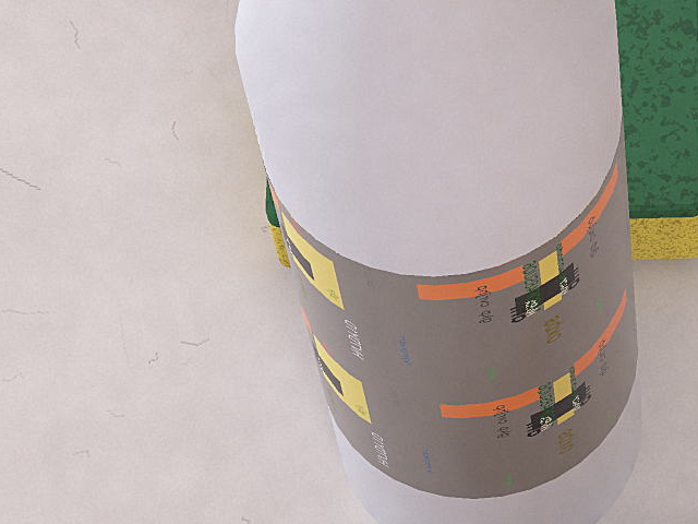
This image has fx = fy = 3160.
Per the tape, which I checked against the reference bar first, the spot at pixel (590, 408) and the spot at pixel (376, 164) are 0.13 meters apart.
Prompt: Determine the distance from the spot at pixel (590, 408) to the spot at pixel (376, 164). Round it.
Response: 0.13 meters

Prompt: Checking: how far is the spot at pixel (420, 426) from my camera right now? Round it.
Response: approximately 0.69 meters

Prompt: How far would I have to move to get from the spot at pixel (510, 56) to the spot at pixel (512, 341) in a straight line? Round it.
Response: approximately 0.09 meters

